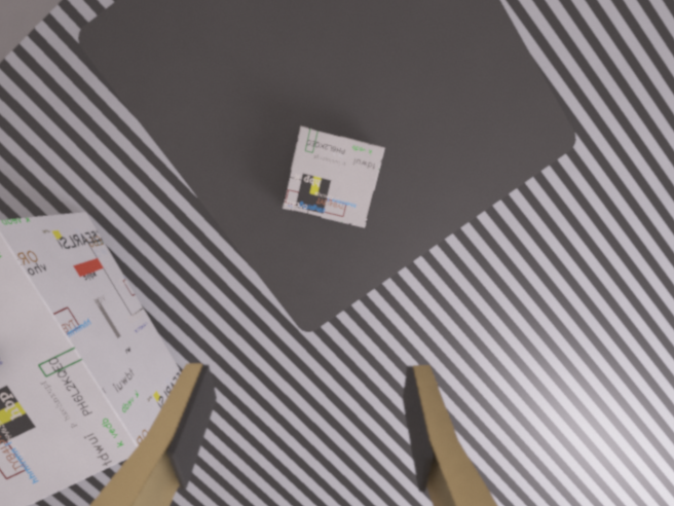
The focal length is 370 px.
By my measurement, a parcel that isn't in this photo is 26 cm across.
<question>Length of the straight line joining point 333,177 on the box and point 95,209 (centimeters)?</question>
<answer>21.2cm</answer>
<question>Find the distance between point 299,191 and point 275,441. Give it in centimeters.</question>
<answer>24.9cm</answer>
